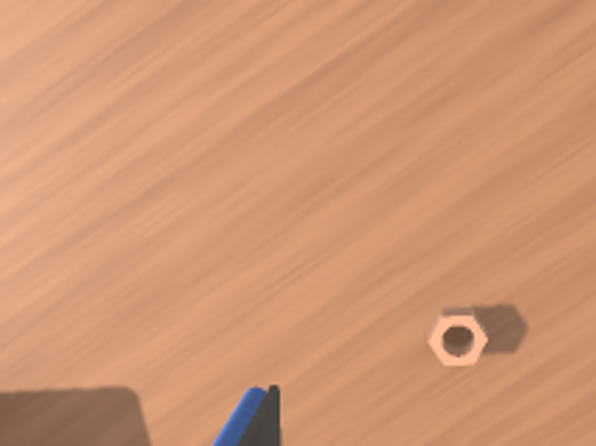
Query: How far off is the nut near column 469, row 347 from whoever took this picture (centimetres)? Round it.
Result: 22 cm.
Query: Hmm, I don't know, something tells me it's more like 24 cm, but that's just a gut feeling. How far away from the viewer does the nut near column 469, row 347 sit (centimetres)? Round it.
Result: The depth is 22 cm.
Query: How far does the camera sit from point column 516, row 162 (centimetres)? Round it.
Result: The camera is 21 cm from point column 516, row 162.
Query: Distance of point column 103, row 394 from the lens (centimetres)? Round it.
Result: The depth is 24 cm.
